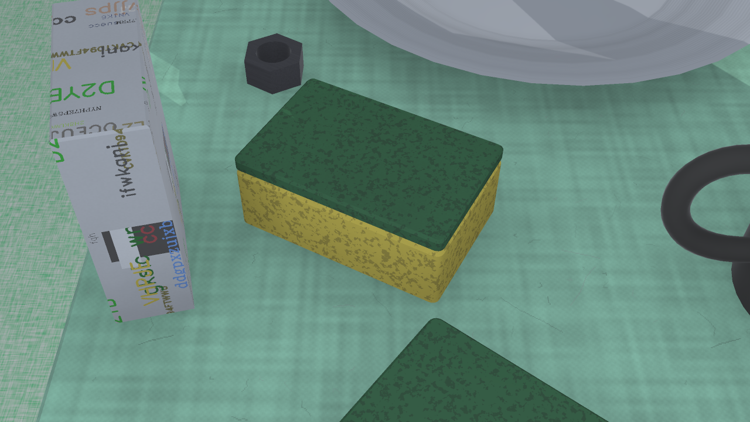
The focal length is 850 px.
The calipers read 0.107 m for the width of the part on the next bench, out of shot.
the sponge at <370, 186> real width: 0.065 m.
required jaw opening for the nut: 0.027 m.
